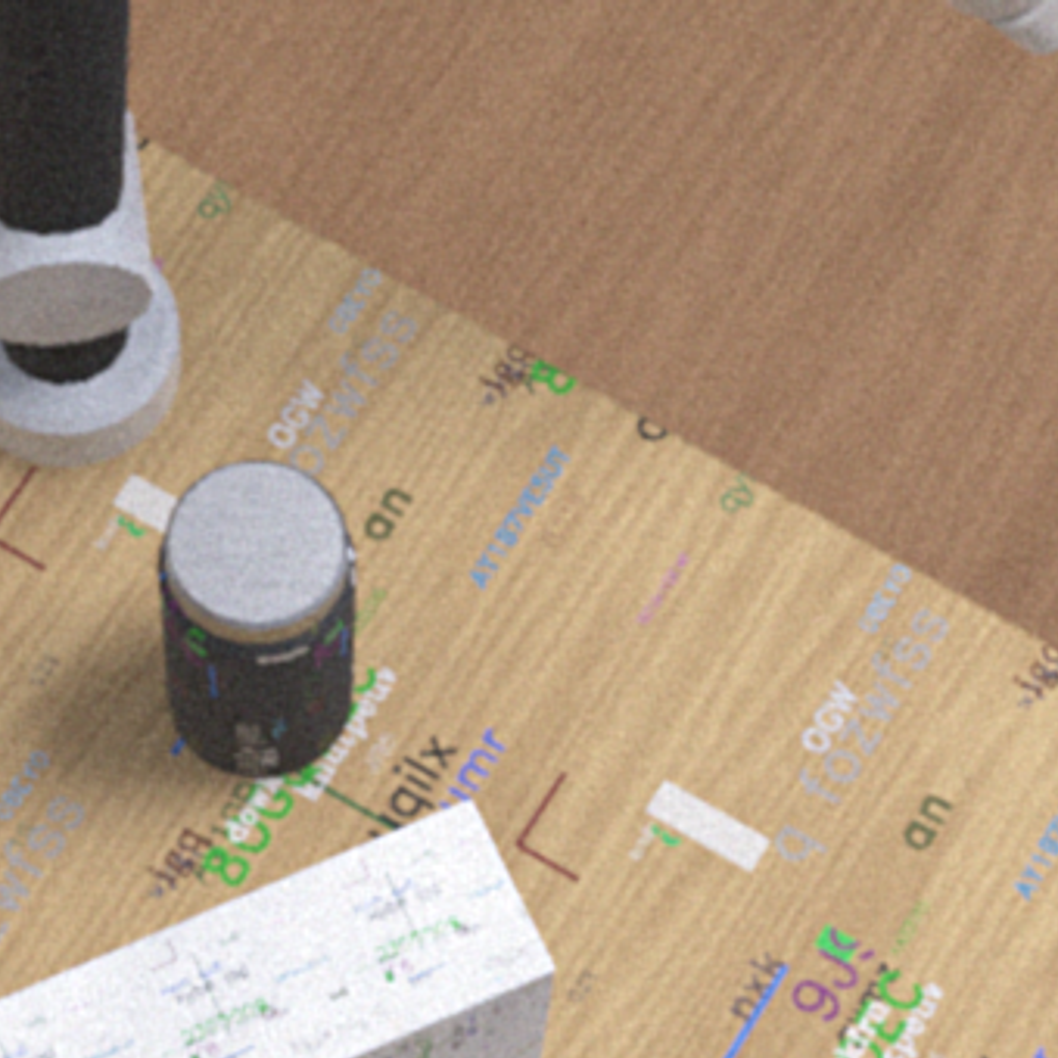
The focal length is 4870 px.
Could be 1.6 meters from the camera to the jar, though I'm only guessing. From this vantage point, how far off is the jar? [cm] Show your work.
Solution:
True size ≈ 6.1 cm
Endpoints: (163, 619), (353, 619)
Size in pixels = 353 − 163 = 190 px
Depth = focal length × true size / size in pixels = 4870 × 6.1 / 190 = 156.4 cm
